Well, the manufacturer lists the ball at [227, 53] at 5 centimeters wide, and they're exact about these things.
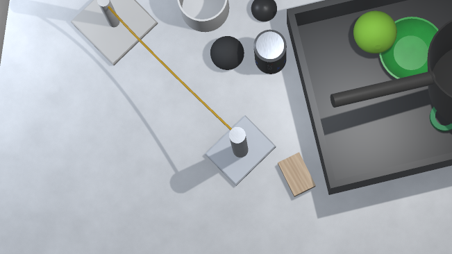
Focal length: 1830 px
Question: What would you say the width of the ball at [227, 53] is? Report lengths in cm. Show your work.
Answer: Actual size: about 5.0 cm, as given
No estimate is needed, so the answer is 5.0 cm.
